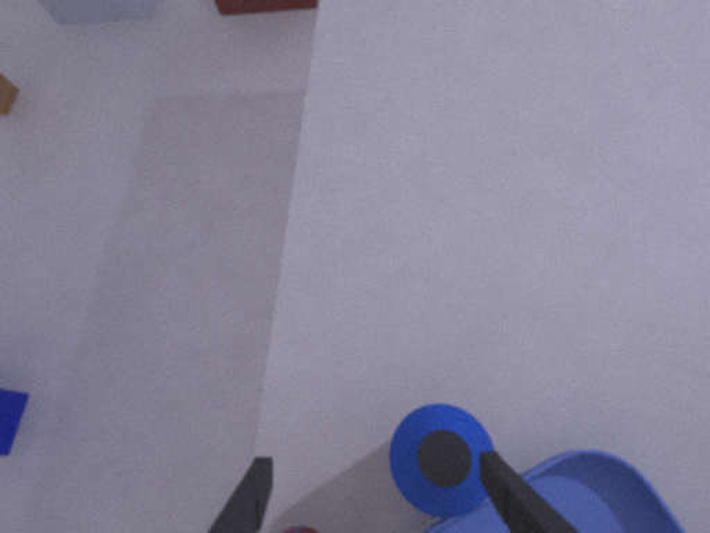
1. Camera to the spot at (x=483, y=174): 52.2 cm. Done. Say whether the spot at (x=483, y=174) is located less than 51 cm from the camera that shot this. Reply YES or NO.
NO
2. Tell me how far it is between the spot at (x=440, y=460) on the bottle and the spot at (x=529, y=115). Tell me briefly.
43.3 cm
